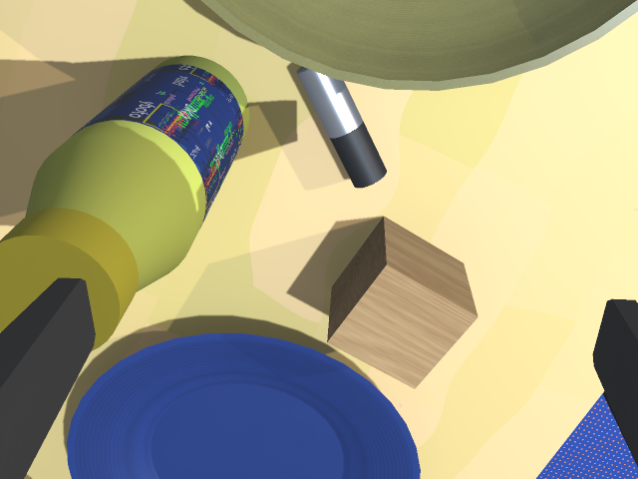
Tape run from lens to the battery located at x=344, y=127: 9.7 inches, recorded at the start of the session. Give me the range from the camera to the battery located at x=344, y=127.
9.7 inches
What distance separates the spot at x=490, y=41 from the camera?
8.4 inches
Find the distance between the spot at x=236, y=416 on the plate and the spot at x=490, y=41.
8.3 inches
